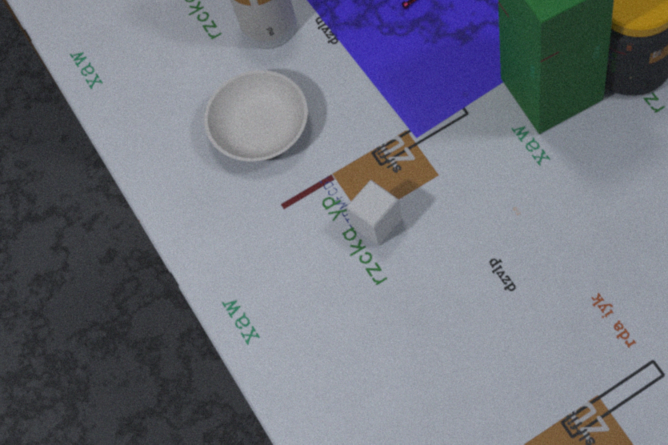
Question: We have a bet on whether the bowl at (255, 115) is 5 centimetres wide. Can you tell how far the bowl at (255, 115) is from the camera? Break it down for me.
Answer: True span ≈ 9.2 cm
Endpoints: (209, 139), (302, 92)
Apparent span = √((302 - 209)² + (139 - 92)²) = 104 px
Focal length ≈ 1340 px
Distance = focal length · true span / apparent span = 1340 · 9.2 / 104 = 118.5 cm
